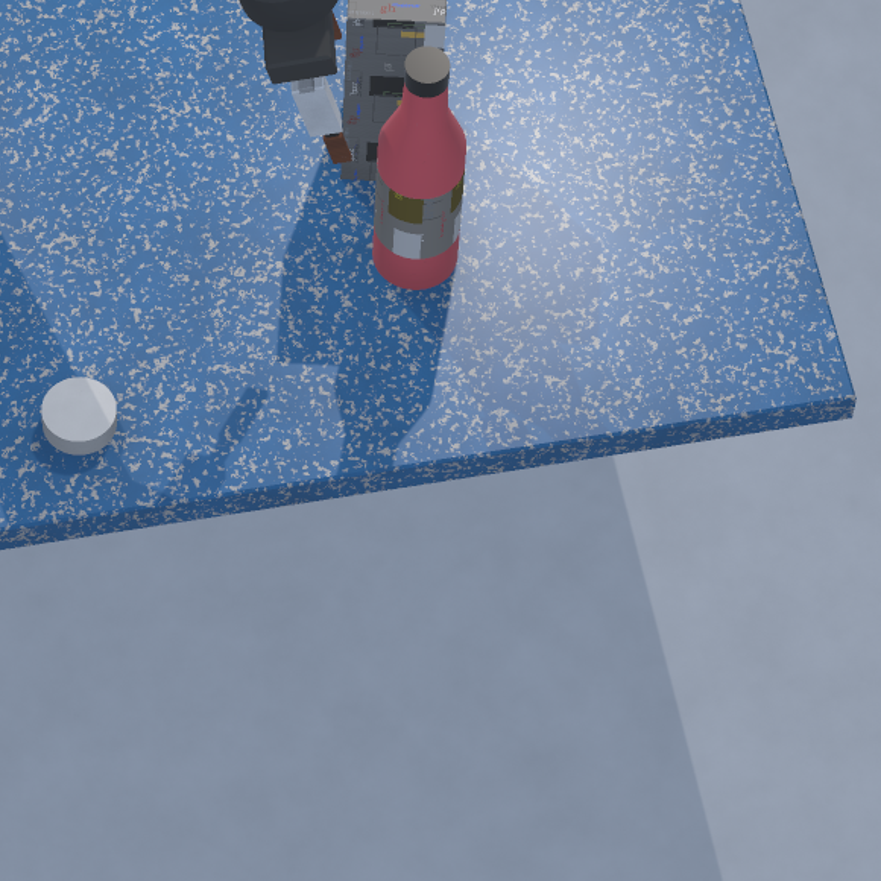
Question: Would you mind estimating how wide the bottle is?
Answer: approx. 6 centimeters

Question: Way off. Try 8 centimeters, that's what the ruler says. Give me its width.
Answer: 8 centimeters

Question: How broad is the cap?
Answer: approx. 7 centimeters

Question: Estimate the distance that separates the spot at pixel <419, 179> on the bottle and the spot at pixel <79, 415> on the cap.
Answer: approx. 38 centimeters

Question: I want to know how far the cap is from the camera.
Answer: approx. 435 centimeters

